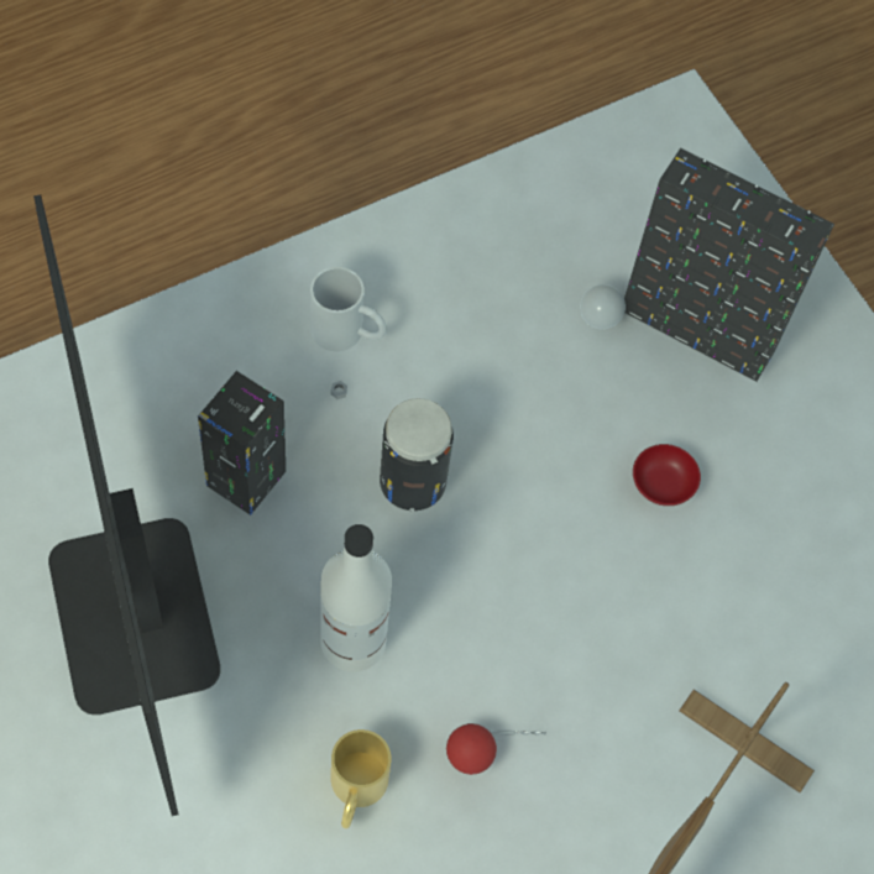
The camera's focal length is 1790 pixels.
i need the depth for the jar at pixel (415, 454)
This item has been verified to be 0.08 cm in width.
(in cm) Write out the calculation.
0.08 cm can't be right, so I'll go by the picture.
Real span ≈ 7.8 cm
Opposite edges: (382, 451), (450, 457)
Span in pixels = √((450 - 382)² + (457 - 451)²) = 68 px
Distance = focal length × real span / span in pixels = 1790 × 7.8 / 68 = 205.3 cm
